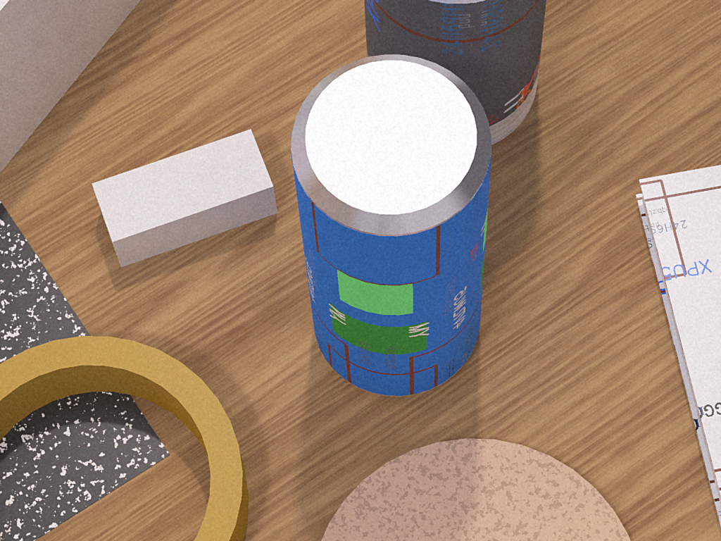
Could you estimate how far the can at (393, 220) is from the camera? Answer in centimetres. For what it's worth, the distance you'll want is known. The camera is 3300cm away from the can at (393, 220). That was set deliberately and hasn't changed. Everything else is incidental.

3300cm can't be right. It looks like about 55.5cm.

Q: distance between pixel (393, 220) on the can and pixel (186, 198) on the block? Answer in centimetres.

Approximately 14.3cm.

